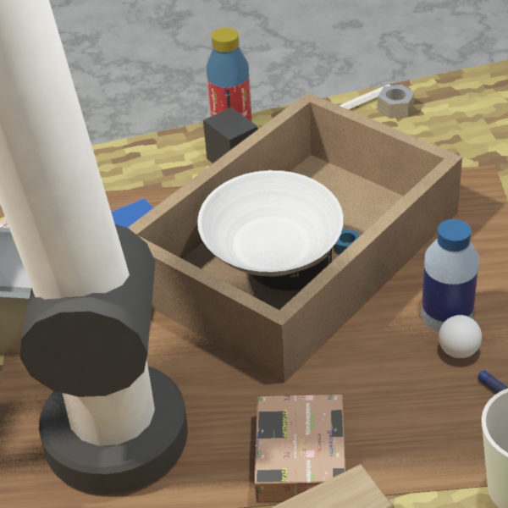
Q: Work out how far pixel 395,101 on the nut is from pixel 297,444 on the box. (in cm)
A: 52.7
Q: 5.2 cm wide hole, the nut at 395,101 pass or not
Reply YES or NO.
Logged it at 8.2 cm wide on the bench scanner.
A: NO
